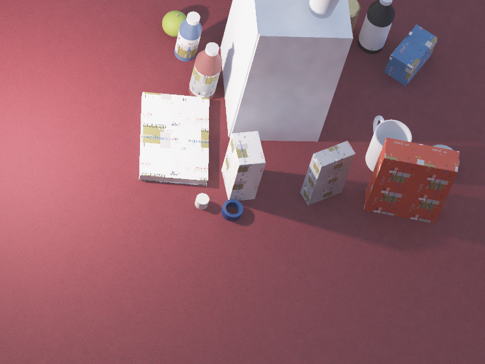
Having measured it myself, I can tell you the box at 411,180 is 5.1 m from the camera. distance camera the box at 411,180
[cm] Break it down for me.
Distance from the camera ≈ 510.0 cm (given)
There's nothing to calculate: the depth is 510.0 cm.
